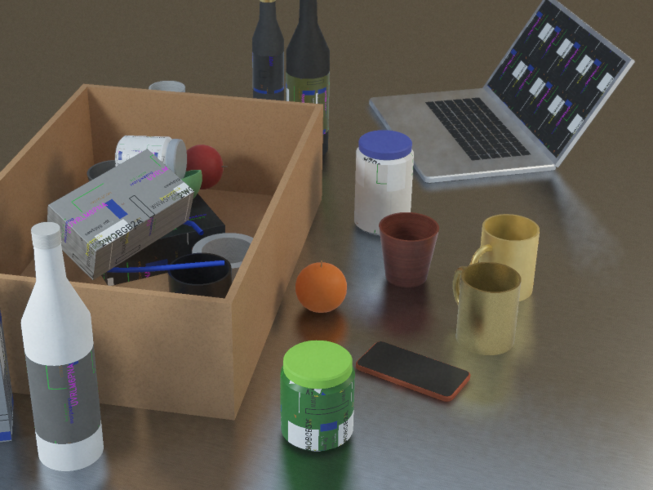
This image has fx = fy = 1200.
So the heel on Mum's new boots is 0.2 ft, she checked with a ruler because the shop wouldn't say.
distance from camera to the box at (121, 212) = 5.1 ft
